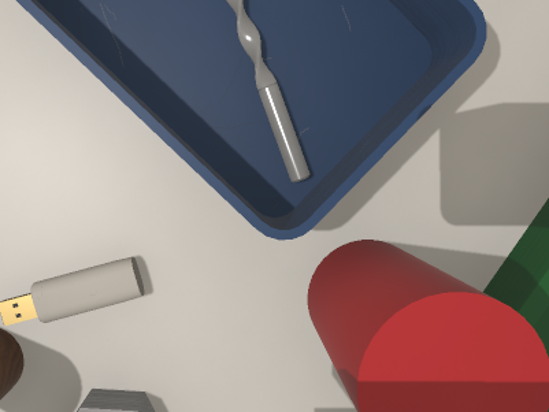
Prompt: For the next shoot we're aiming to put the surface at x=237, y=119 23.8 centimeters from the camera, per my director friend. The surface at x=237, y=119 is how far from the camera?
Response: about 20.3 centimeters

